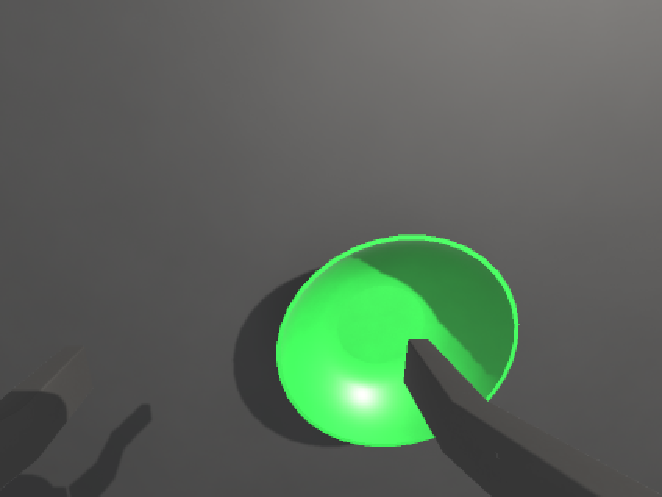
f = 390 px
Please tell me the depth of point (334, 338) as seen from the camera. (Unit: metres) 0.309 metres
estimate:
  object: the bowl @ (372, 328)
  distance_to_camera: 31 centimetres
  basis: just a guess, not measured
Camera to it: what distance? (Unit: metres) 0.312 metres
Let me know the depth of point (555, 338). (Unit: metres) 0.344 metres
